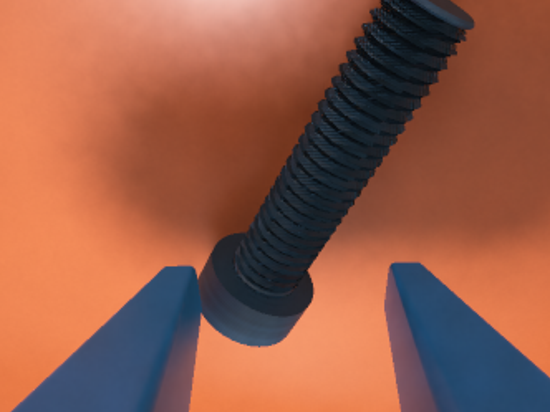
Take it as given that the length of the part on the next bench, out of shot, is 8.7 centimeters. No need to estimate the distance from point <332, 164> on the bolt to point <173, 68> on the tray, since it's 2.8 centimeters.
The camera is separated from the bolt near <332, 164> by 7.3 centimeters.
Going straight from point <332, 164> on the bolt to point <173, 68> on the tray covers 2.8 centimeters.
